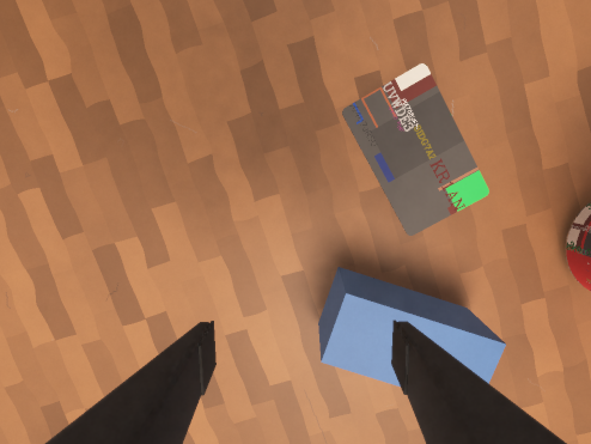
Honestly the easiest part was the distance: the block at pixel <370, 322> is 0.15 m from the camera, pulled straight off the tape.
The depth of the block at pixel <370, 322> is 0.15 m.
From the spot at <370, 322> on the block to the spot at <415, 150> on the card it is 0.092 m.
